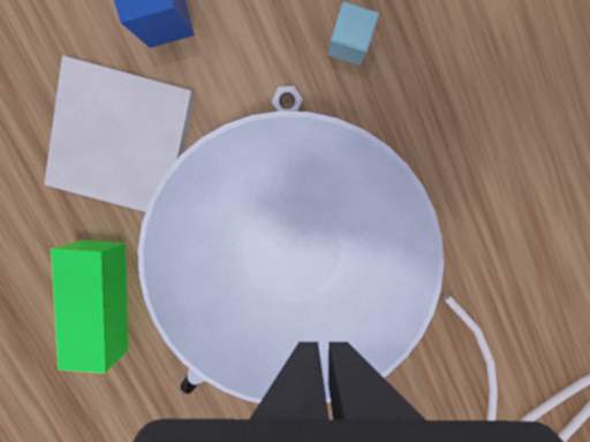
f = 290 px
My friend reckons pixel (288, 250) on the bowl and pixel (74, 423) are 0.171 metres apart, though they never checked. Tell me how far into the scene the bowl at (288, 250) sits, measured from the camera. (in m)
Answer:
0.23
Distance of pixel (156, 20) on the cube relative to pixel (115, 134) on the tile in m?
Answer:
0.083
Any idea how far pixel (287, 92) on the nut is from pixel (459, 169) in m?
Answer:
0.141
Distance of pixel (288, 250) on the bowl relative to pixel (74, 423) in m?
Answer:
0.253
